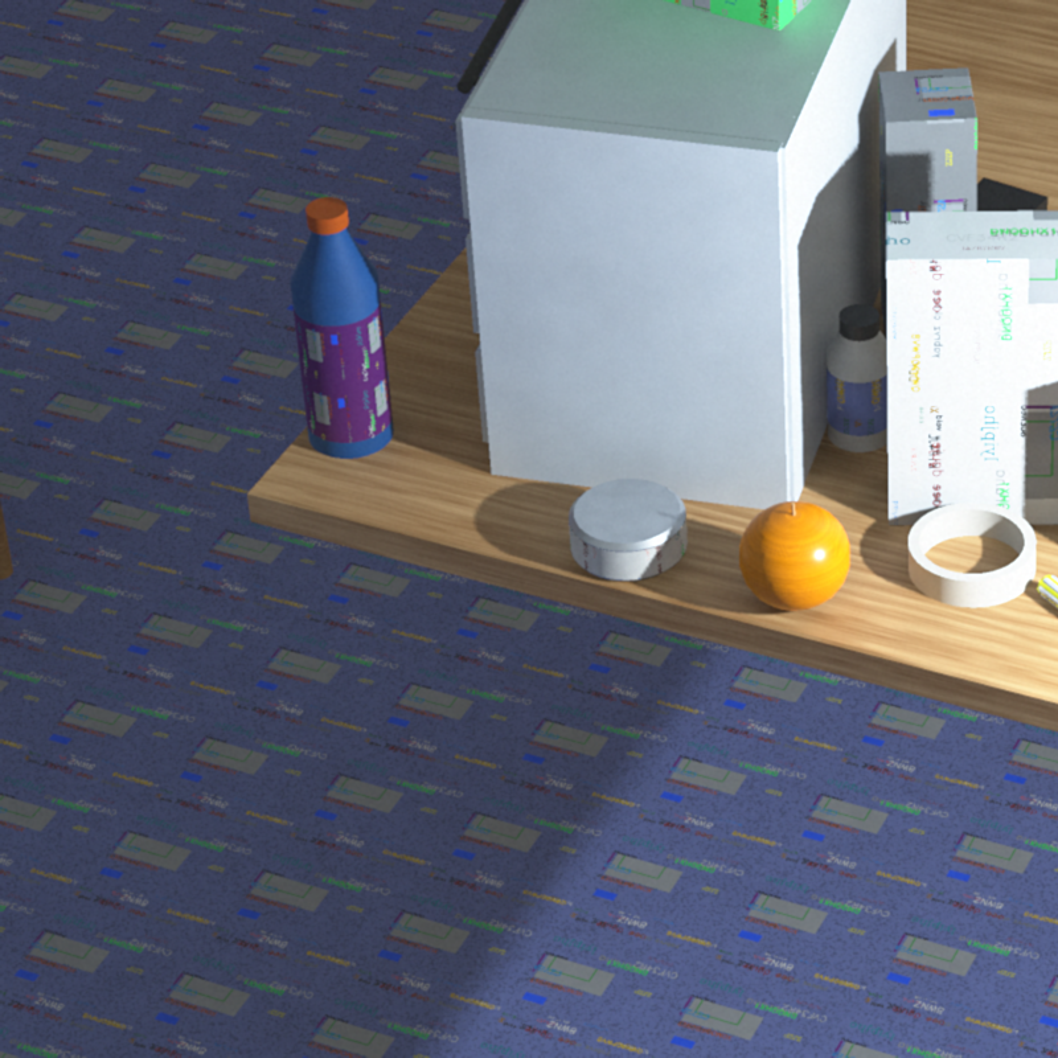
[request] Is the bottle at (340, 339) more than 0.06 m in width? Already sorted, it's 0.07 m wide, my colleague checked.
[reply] yep
